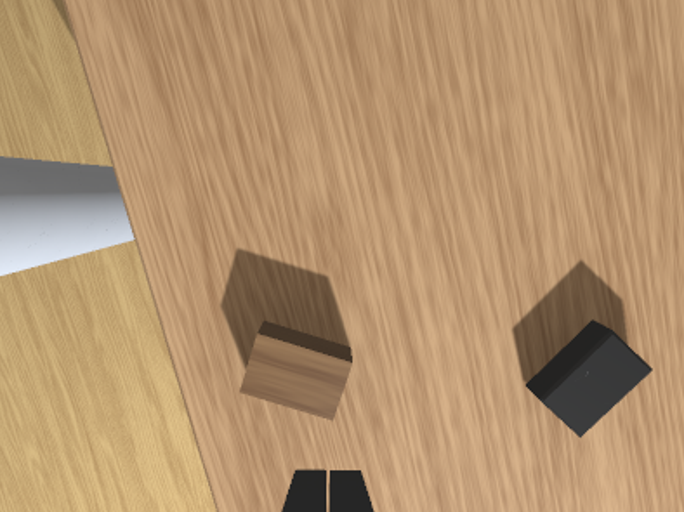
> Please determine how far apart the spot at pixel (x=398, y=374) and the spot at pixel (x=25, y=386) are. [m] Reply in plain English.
The distance from the spot at pixel (x=398, y=374) to the spot at pixel (x=25, y=386) is 0.994 m.
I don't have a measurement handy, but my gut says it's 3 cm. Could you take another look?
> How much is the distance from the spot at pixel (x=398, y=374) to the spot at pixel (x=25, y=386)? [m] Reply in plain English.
The 3D distance between the spot at pixel (x=398, y=374) and the spot at pixel (x=25, y=386) comes to 0.994 m.
